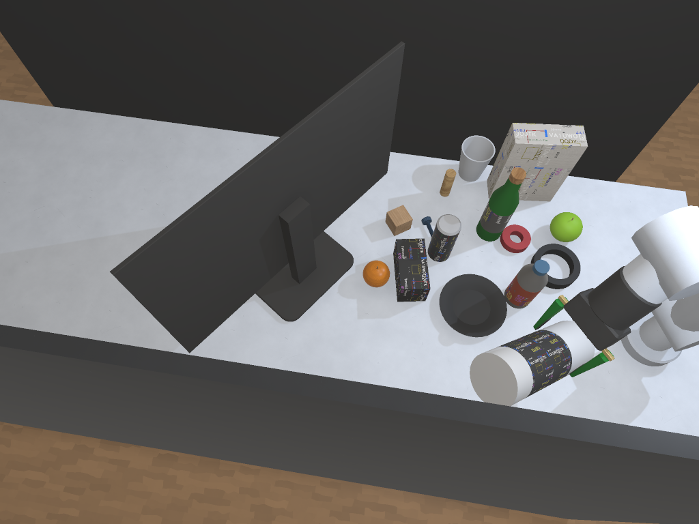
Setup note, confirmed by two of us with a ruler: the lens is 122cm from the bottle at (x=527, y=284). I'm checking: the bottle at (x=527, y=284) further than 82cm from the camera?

yes

